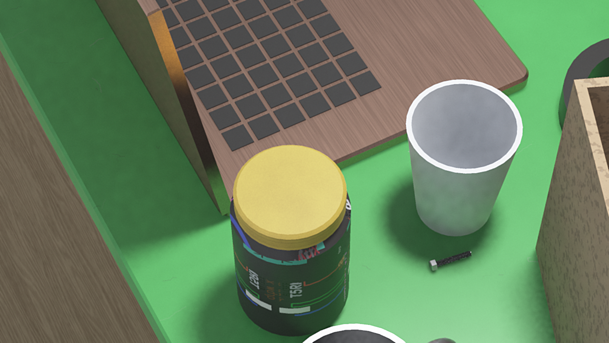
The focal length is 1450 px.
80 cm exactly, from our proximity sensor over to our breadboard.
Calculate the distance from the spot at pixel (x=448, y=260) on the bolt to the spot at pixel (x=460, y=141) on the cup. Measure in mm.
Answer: Around 76 mm.
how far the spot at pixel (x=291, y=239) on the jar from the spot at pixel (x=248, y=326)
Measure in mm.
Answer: Around 115 mm.
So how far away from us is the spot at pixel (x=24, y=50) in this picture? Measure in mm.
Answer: Around 1004 mm.
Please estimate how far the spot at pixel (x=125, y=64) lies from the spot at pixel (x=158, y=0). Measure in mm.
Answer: Around 52 mm.
